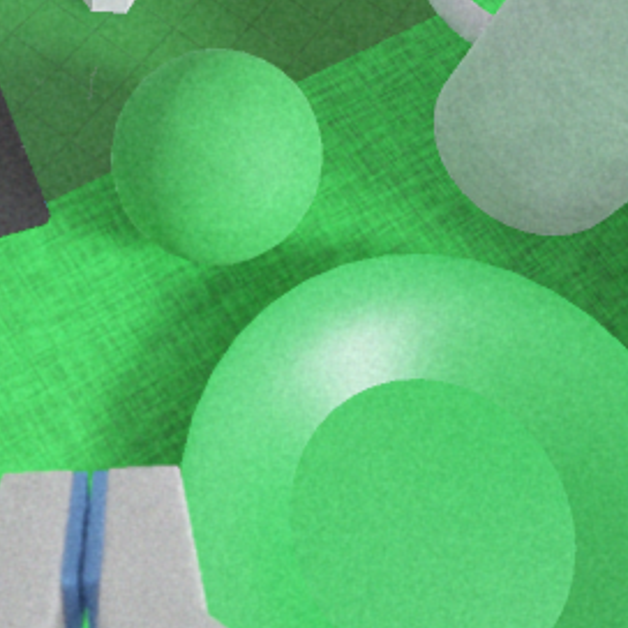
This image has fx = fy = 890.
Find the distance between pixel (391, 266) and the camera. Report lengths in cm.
about 25.7 cm
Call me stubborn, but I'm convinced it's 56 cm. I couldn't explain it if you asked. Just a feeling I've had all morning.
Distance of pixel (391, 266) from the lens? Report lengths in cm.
about 25.7 cm
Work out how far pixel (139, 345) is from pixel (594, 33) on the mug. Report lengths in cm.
about 13.9 cm
